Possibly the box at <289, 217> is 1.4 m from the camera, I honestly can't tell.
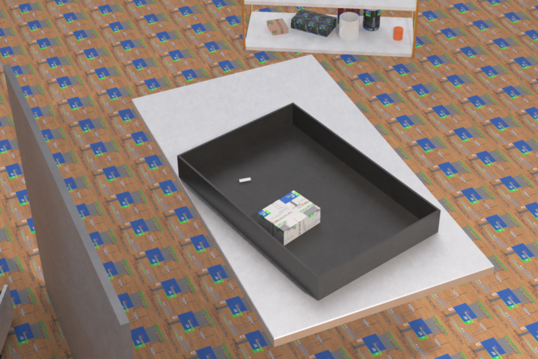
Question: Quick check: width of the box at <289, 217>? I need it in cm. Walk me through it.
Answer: Depth ≈ 282.2 cm
Edges: (267, 231), (311, 202)
Size in pixels = √((311 − 267)² + (231 − 202)²) = 53 px
Focal length ≈ 1100 px
Physical size = depth × size in pixels / focal length = 282.2 × 53 / 1100 = 13.6 cm
